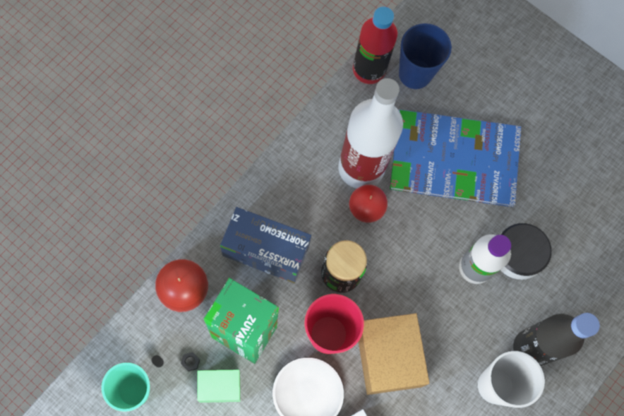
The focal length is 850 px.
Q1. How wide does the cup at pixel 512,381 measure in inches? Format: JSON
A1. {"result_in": 3.4}

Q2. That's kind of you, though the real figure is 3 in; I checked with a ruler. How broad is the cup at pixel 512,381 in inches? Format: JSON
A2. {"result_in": 3}

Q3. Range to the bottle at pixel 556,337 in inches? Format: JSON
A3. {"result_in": 40.2}

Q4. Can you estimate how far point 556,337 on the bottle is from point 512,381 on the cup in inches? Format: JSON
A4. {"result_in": 5.8}

